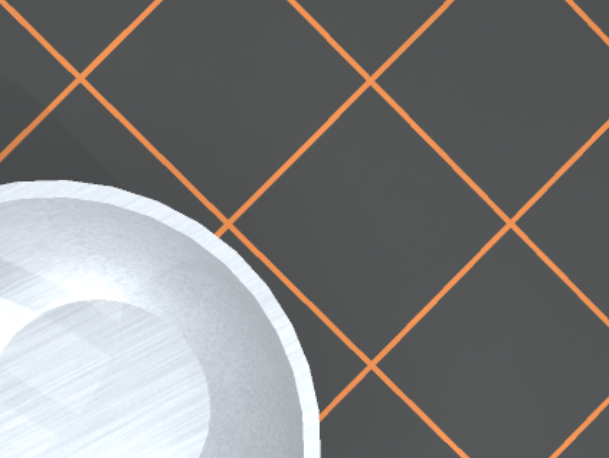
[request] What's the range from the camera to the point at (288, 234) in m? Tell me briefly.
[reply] The point at (288, 234) sits about 0.149 metres away.
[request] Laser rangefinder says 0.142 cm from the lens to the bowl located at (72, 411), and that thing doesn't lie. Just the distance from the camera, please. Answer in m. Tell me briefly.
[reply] About 0.142 metres, going by the photo. Is 0.142 cm a typo?
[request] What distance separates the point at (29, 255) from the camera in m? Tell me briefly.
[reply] Roughly 0.134 metres.
